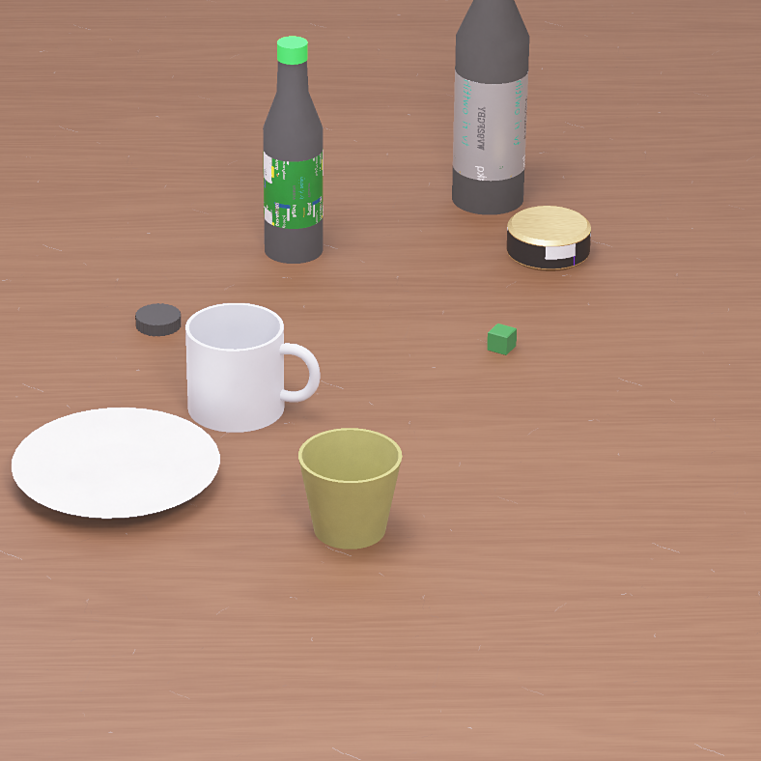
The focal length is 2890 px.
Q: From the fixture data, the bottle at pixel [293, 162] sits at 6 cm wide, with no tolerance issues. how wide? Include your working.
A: Physical size = 6.0 cm (from the question)
There's nothing to calculate: the width is 6.0 cm.
